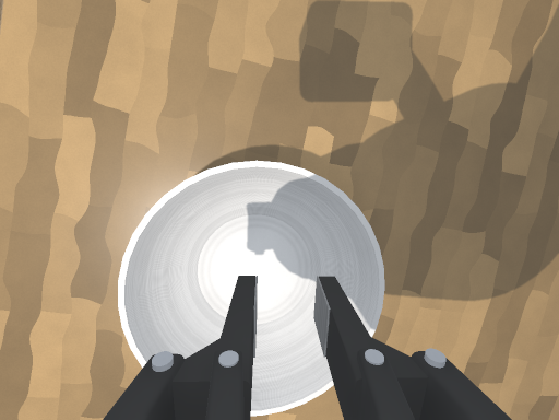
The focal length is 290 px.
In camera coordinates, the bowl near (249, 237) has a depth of 17.7 centimeters.
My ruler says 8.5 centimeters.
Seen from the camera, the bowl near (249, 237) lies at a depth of 8.5 centimeters.
